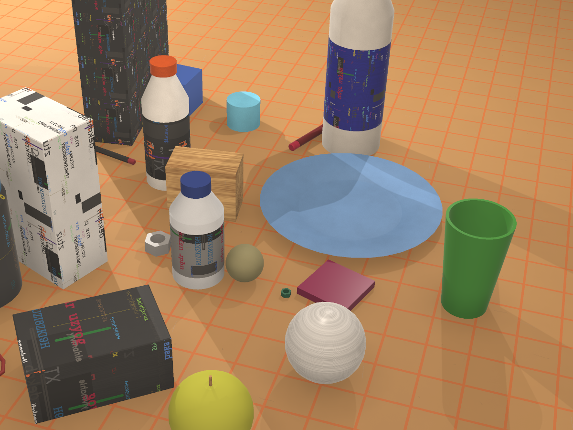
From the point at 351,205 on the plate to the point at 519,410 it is 33.5 cm.
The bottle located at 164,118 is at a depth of 99.6 cm.
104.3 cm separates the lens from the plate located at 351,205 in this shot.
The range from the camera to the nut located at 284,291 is 91.6 cm.
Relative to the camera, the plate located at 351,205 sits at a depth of 104.3 cm.
